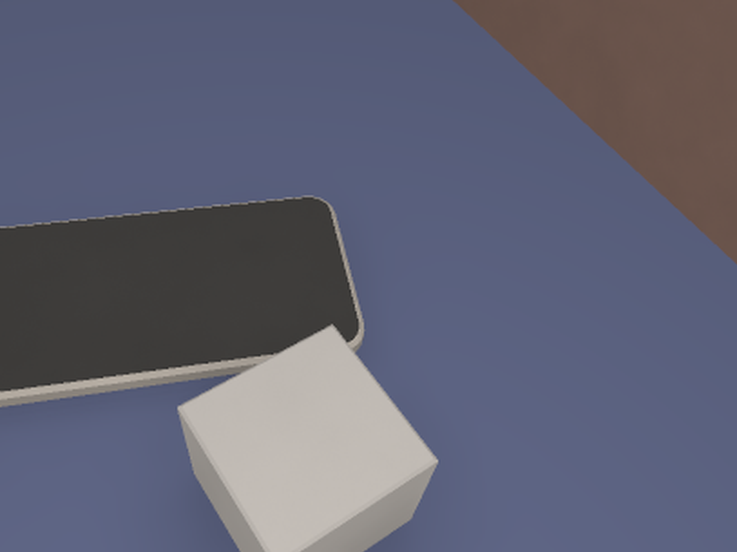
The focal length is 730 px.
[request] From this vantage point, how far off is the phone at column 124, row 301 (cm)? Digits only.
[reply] 26.1
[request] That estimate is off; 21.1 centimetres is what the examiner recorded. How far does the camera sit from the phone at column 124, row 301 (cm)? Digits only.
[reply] 21.1
